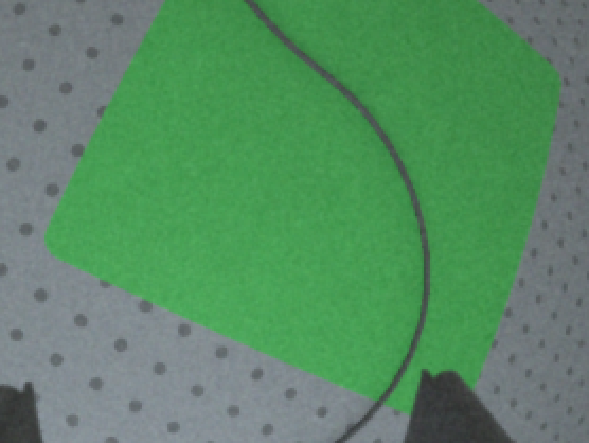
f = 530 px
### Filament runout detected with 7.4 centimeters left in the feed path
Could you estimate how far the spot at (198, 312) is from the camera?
Estimated at 31.9 centimeters.

